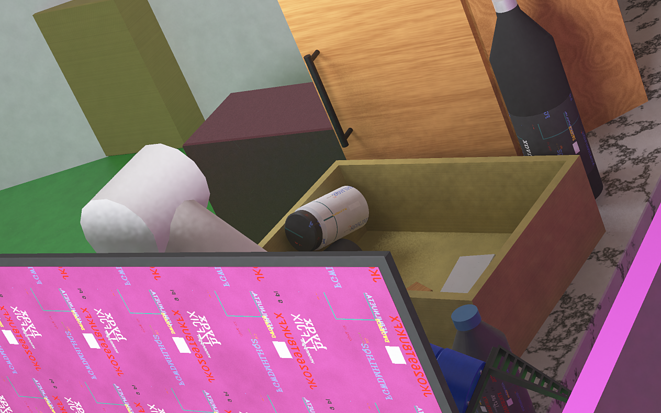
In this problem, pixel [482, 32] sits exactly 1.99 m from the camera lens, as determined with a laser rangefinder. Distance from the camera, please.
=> 1.99 m.
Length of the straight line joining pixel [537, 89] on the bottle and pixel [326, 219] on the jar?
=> 0.33 m.
